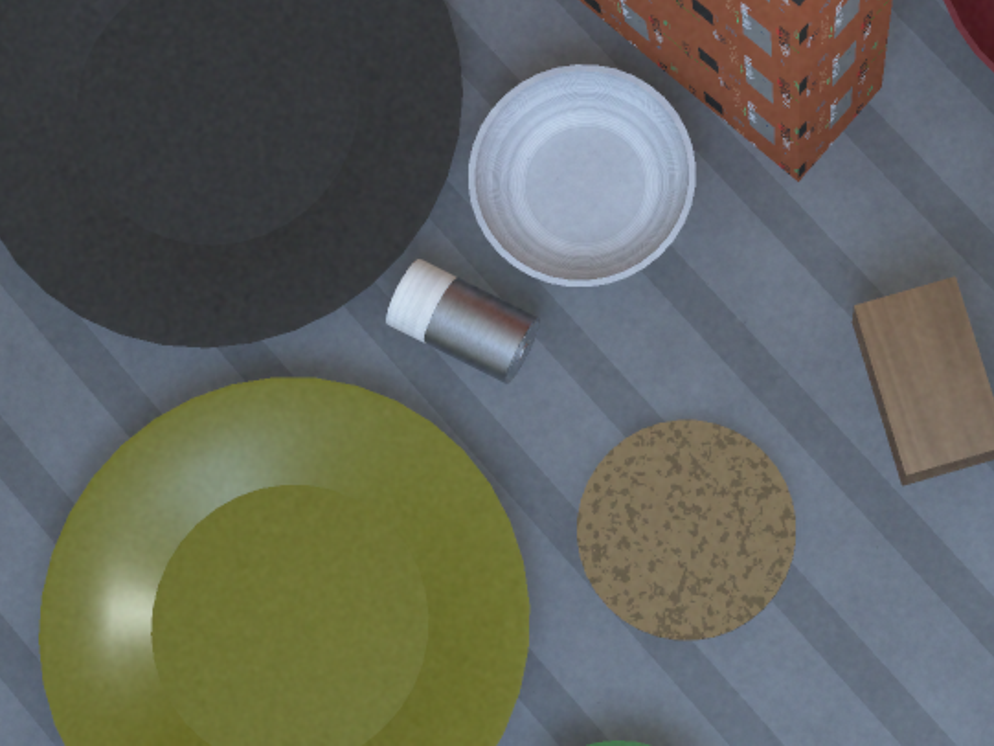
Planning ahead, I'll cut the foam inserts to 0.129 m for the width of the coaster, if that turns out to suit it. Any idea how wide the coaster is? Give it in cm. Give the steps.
Distance from the camera ≈ 117.9 cm
Endpoints: (577, 531), (794, 531)
Span in the image = 794 - 577 = 217 px
Focal length ≈ 2670 px
Real span = distance from the camera × span in the image / focal length = 117.9 × 217 / 2670 = 9.6 cm
